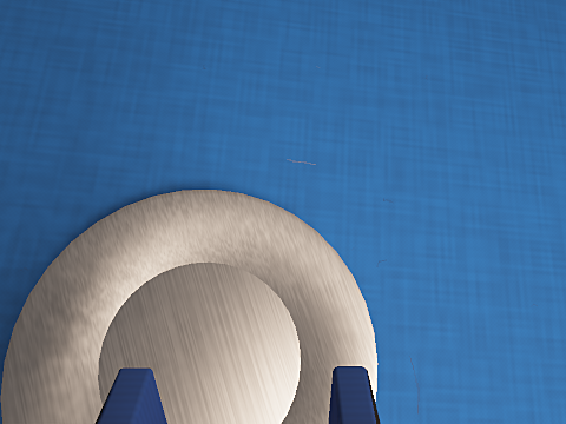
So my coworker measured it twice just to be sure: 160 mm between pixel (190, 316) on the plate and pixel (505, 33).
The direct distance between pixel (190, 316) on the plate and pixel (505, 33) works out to 160 mm.
